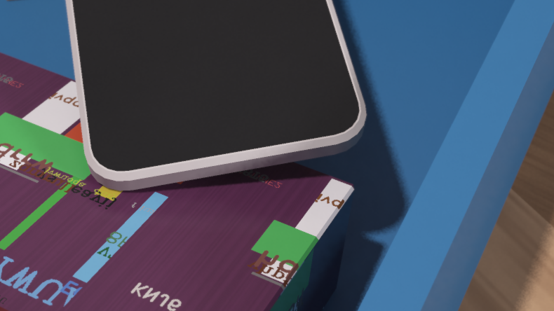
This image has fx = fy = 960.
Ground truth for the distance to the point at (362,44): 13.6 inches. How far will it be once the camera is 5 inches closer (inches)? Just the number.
8.6
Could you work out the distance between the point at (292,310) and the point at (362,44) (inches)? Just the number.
5.3
